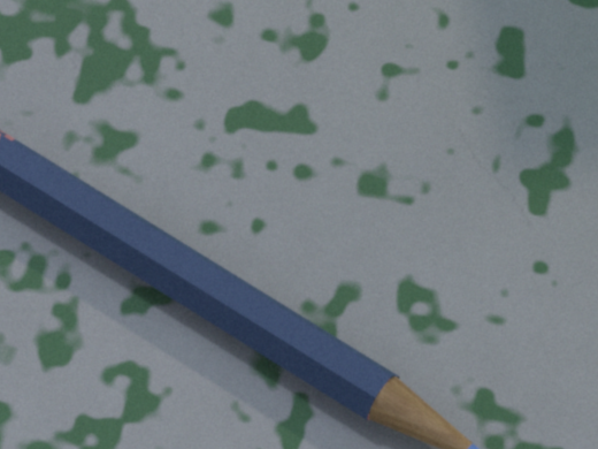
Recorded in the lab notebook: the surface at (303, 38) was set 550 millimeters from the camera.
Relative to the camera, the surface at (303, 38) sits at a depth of 550 millimeters.
